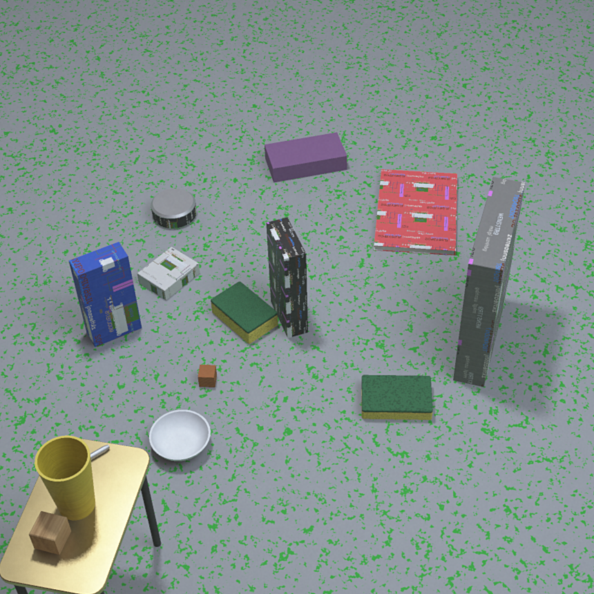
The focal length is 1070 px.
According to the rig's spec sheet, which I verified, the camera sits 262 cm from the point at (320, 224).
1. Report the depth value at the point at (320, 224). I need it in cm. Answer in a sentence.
It's 262 cm, as stated.
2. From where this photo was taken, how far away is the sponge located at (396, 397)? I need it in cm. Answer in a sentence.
That's 221 cm.
